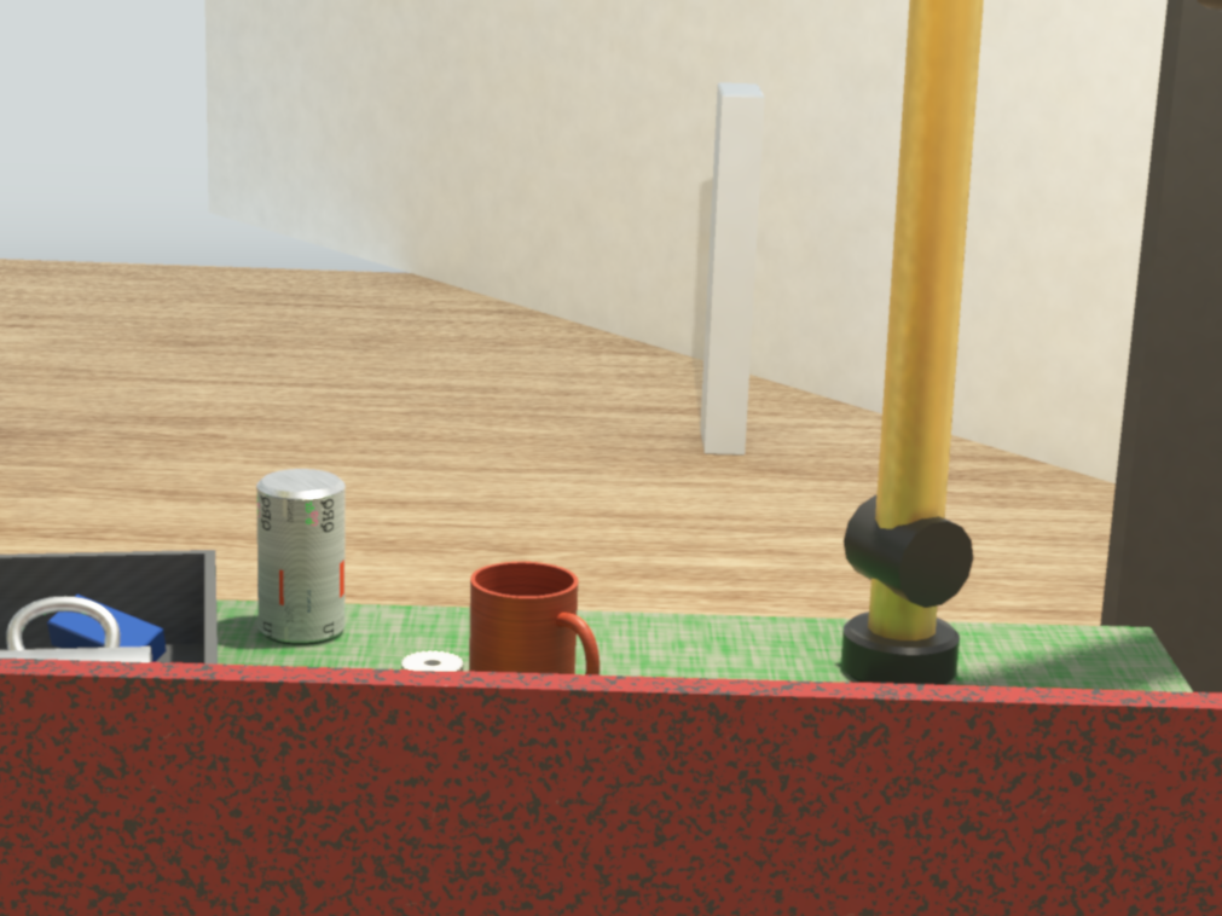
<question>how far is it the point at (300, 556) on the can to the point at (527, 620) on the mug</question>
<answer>0.23 metres</answer>
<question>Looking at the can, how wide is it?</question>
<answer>0.06 metres</answer>
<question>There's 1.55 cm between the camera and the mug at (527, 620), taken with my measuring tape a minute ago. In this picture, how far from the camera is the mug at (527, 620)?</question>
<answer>I think there's been a mix-up: it looks like 1.55 metres, not 1.55 cm.</answer>
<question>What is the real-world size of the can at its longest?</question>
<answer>0.13 metres</answer>
